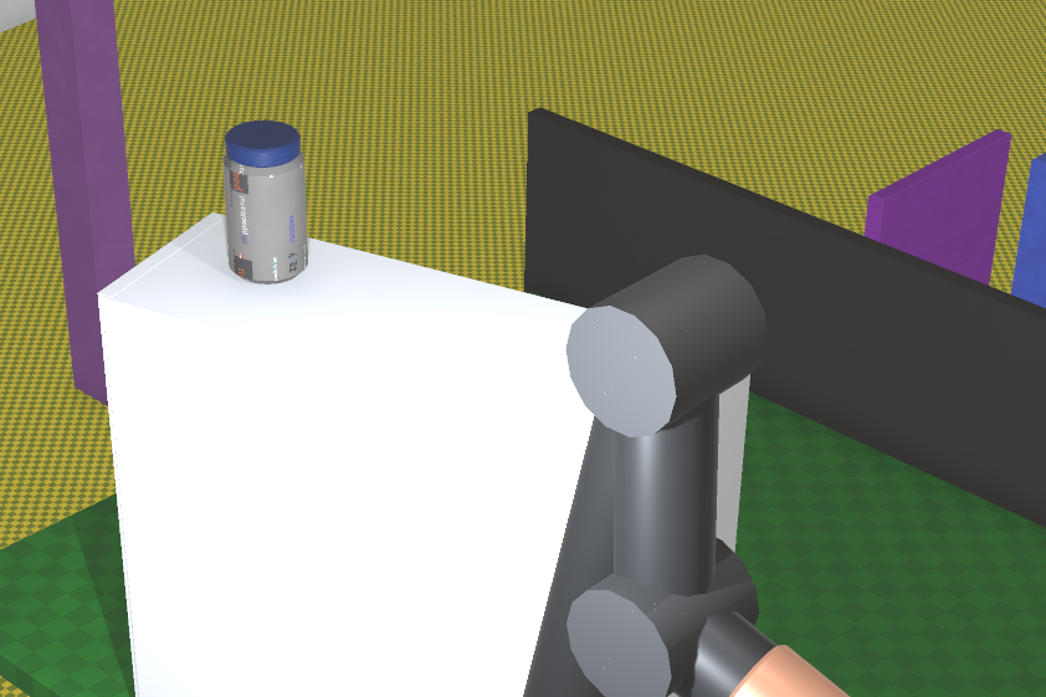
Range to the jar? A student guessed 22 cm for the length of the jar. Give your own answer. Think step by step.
Actual span: about 12.3 cm
Edges: (261, 120), (270, 284)
Apparent span = sqrt((270 - 261)^2 + (284 - 120)^2) = 164 px
Focal length: about 2240 px
Distance = focal length * actual span / apparent span = 2240 * 12.3 / 164 = 168.0 cm
